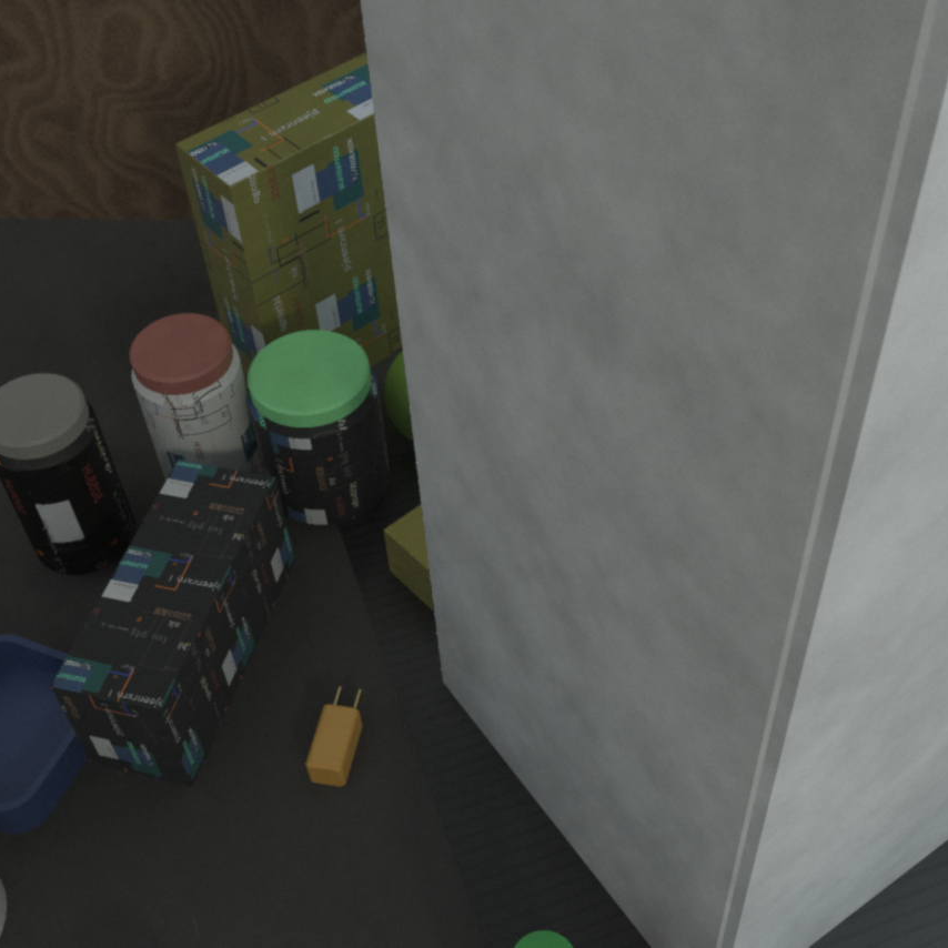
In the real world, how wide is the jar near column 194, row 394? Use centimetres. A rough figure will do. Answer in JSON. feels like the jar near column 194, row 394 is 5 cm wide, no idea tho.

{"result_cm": 7}

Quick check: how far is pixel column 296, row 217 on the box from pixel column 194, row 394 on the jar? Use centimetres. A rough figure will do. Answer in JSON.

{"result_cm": 14}

